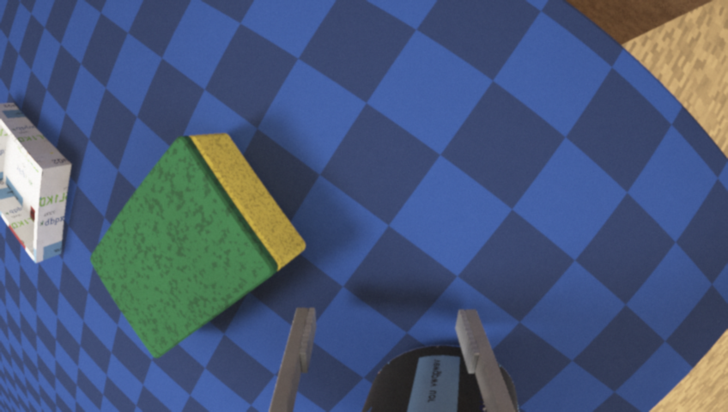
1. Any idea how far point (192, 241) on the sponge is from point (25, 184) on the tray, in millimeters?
230 mm
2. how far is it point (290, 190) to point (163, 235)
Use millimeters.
61 mm
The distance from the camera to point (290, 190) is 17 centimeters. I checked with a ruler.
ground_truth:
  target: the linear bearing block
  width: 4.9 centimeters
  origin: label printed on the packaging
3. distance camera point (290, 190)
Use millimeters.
170 mm
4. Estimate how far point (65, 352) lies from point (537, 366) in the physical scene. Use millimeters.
394 mm
